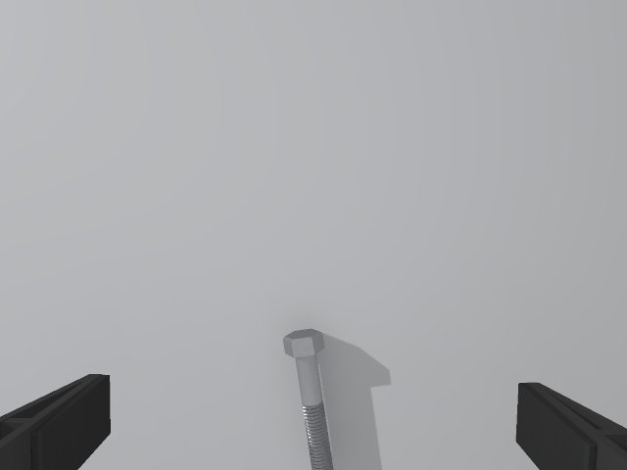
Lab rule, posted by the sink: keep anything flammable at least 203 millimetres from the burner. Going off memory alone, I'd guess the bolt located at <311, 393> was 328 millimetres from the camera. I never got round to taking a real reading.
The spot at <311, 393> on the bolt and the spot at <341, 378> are 11 millimetres apart.
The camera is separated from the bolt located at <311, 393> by 123 millimetres.
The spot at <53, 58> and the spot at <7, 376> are 89 millimetres apart.
